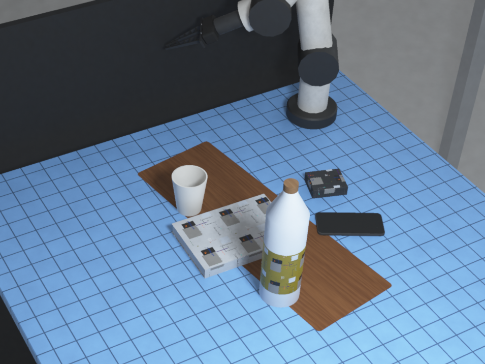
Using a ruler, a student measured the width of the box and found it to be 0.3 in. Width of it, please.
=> About 0.3 feet, going by the photo. Is 0.3 in a typo?
